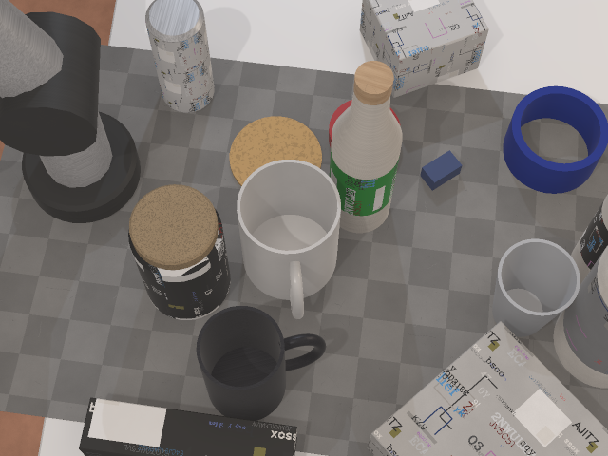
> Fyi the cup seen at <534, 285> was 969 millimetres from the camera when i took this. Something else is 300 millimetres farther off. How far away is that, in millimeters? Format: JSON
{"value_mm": 1269}
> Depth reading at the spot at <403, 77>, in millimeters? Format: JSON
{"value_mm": 1037}
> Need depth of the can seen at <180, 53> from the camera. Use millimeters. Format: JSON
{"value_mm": 959}
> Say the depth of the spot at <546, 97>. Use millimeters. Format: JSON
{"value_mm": 1021}
